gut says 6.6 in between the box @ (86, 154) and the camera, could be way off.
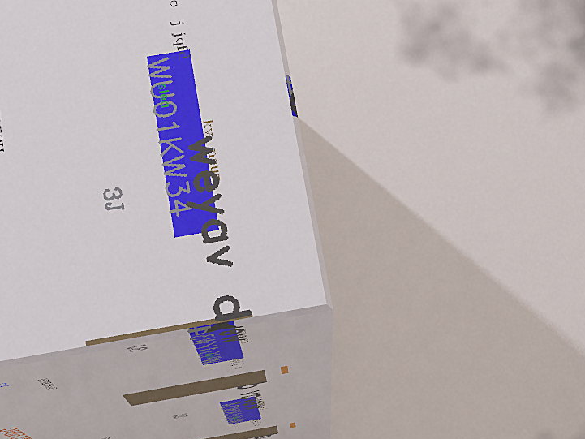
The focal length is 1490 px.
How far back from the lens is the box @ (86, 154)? 8.5 in
